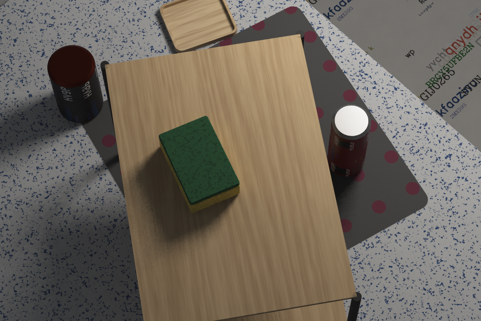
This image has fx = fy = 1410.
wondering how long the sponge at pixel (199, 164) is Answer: 0.1 m
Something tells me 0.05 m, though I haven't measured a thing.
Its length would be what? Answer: 0.1 m
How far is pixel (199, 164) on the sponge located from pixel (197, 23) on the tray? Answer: 0.48 m
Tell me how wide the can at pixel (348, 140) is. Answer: 0.05 m
